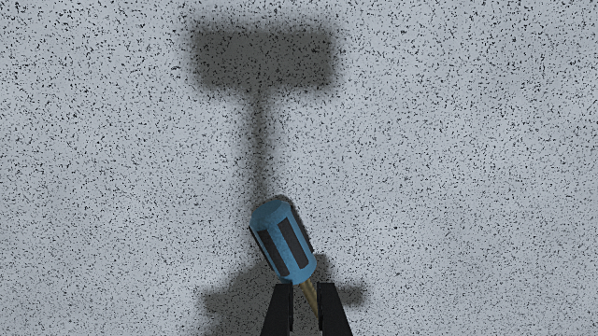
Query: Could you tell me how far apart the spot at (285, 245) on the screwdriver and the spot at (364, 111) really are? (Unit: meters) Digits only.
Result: 0.08
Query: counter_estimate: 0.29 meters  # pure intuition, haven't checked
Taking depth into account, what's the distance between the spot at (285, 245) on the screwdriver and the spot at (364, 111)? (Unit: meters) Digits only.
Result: 0.08
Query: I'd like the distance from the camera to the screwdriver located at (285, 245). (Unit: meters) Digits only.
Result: 0.13
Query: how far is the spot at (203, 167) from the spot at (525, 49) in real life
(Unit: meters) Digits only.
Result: 0.17
